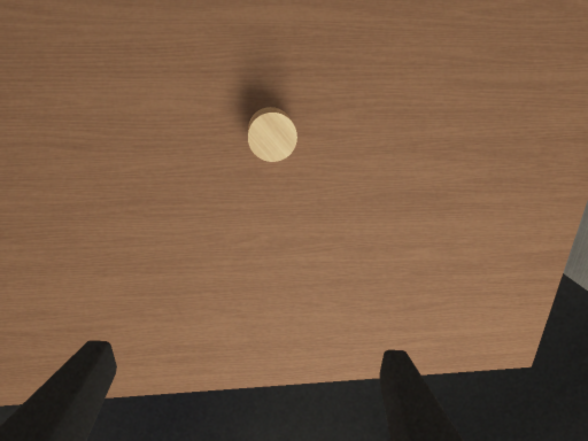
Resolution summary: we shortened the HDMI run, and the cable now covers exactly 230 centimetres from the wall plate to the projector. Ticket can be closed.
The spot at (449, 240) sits 37 centimetres from the camera.
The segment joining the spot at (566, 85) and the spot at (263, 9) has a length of 25 centimetres.
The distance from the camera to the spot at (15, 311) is 35 centimetres.
